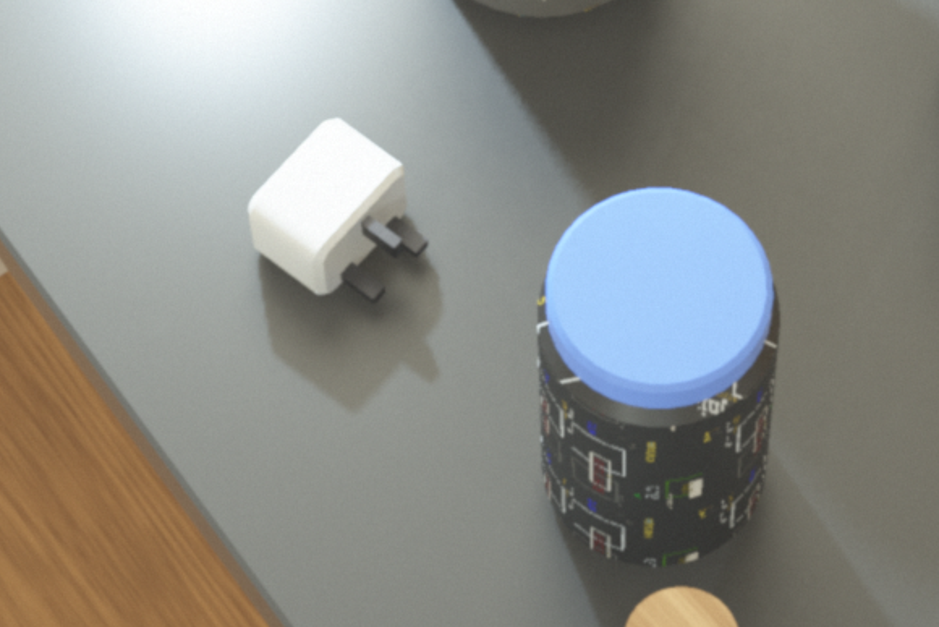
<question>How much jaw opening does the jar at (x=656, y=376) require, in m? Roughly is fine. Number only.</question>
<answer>0.07</answer>
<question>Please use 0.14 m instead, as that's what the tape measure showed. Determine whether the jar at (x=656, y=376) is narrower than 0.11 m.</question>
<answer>No</answer>
